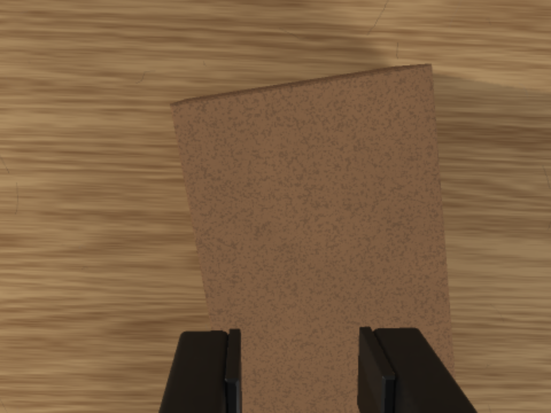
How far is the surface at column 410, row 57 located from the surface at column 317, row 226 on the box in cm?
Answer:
9.5
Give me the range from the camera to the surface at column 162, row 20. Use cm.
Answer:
23.9
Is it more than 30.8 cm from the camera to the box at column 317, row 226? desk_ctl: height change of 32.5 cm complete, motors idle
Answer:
no
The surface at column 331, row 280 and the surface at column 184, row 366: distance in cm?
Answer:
12
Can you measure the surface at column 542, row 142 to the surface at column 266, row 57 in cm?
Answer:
13.3
